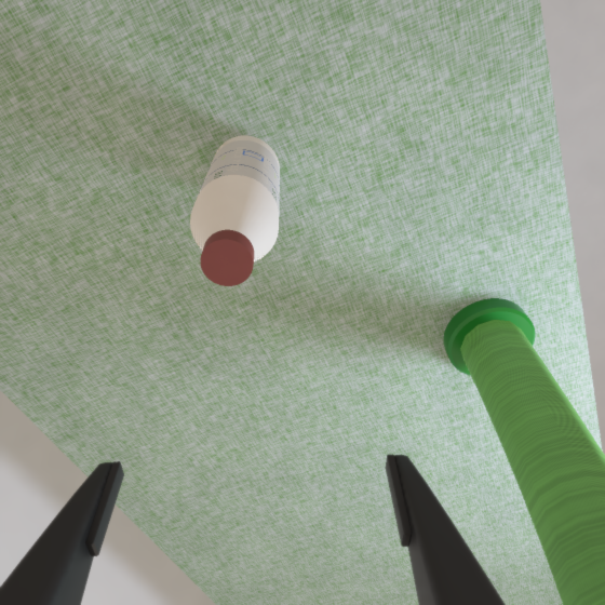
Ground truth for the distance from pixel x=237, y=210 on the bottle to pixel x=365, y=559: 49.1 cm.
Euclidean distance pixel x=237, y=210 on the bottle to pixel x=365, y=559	49.1 cm.
